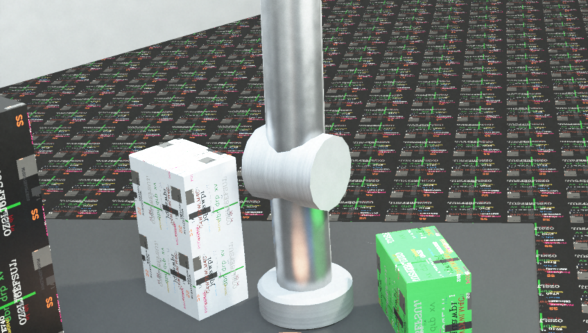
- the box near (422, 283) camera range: 1047mm
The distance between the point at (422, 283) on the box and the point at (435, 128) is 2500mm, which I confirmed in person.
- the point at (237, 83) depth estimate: 4106mm
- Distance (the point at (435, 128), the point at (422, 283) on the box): 2500mm
